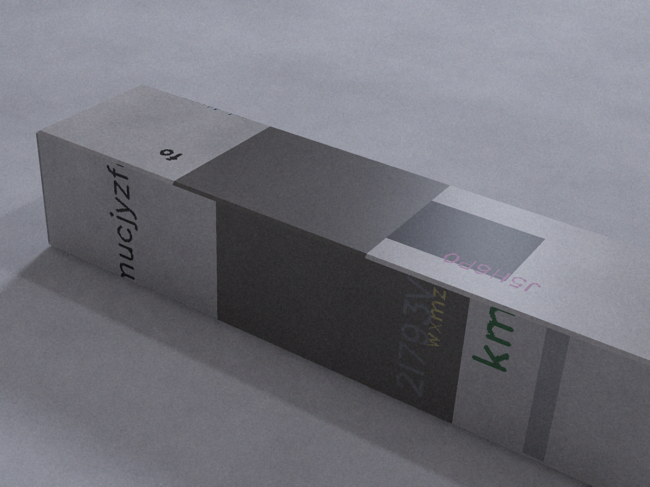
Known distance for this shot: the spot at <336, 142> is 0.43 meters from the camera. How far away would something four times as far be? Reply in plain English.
Going by the figure you gave, it's 1.72 meters.
